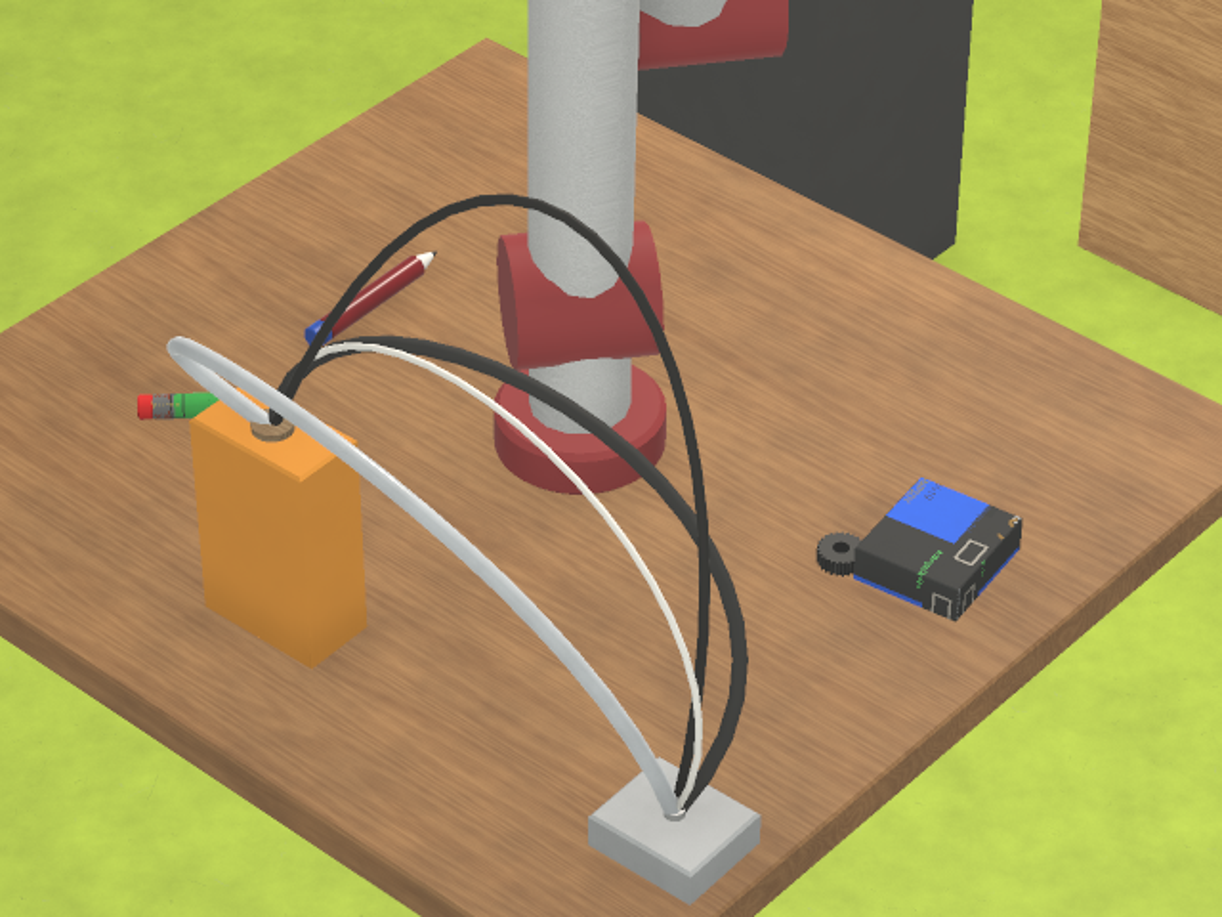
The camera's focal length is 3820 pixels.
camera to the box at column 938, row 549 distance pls roughly 2.41 metres
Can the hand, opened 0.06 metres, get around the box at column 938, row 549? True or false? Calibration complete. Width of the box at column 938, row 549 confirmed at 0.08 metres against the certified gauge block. false
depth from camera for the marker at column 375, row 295 roughly 2.57 metres
